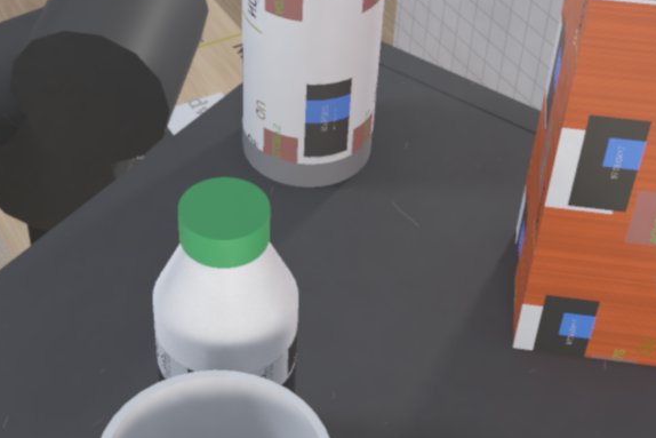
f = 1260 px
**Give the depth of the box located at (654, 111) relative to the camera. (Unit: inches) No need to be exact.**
18 inches

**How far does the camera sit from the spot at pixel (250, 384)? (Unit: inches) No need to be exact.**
16 inches

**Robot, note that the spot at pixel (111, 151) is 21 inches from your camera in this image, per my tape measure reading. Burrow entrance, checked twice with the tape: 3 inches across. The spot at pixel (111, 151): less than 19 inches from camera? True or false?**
false

